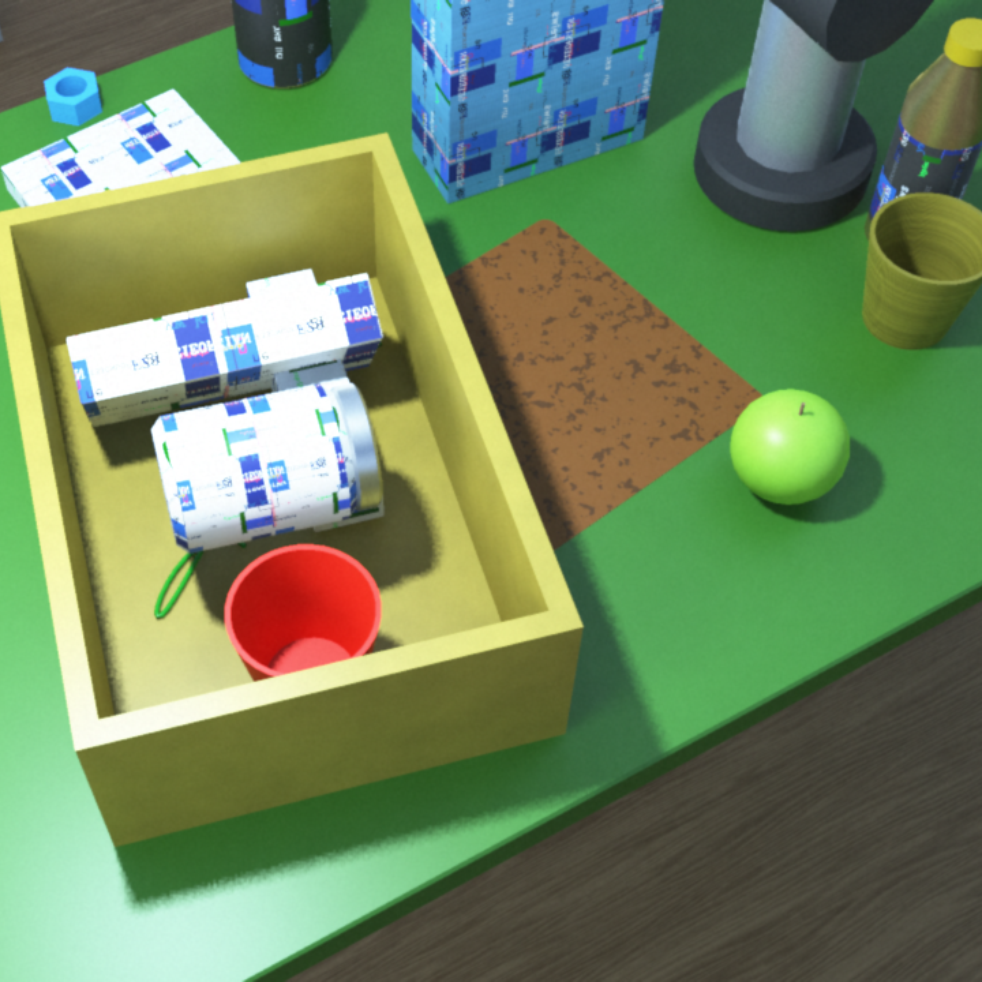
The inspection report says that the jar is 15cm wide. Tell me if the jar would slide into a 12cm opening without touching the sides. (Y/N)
N
